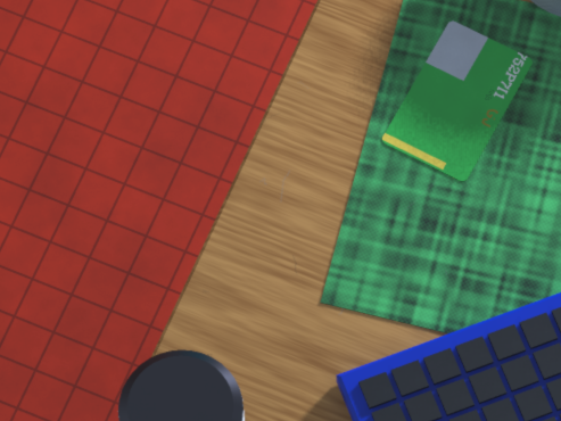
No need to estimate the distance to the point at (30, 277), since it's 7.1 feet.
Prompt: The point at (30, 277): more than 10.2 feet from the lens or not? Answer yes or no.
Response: no

